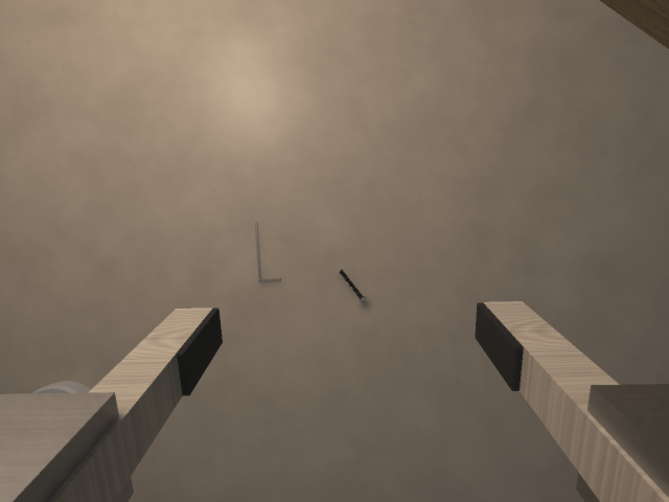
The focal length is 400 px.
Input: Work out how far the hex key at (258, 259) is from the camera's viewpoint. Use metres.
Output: 0.44
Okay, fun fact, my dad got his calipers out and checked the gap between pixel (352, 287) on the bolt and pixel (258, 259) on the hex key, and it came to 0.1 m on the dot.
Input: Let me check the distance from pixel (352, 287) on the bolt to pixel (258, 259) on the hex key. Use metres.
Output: 0.1
